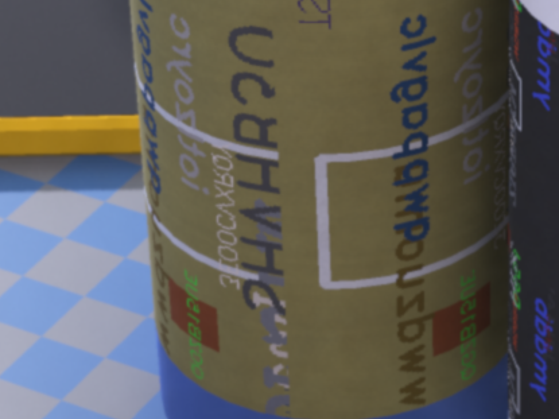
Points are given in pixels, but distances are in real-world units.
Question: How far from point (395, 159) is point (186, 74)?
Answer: 3.2 cm

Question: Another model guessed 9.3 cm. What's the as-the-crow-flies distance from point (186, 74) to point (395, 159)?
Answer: 3.2 cm

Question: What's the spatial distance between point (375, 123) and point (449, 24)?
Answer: 1.8 cm

